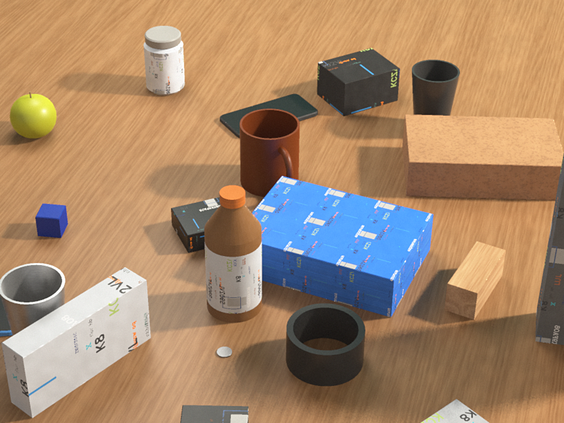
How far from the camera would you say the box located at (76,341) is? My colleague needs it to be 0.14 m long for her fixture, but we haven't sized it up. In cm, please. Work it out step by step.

True size: about 18.9 cm
Edges: (9, 385), (147, 293)
Size in the image = sqrt((147 - 9)^2 + (385 - 293)^2) = 166 px
Focal length: about 1190 px
Distance = focal length * true size / size in the image = 1190 * 18.9 / 166 = 135.5 cm
